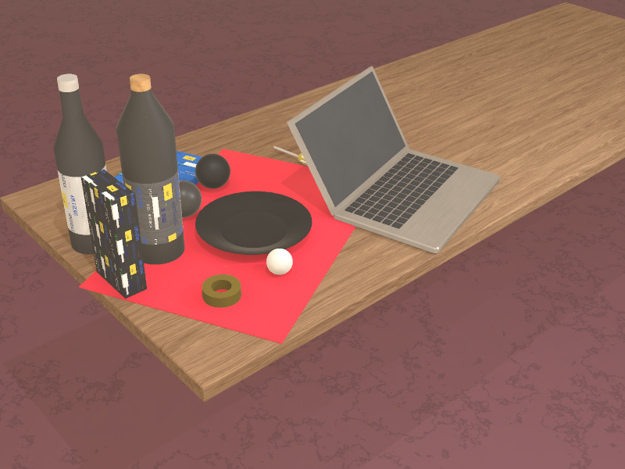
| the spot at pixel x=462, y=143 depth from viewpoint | 66.9in. |
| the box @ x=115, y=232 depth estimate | 46in. |
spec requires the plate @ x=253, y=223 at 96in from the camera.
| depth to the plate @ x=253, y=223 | 55.8in. |
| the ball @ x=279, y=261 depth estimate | 50in. |
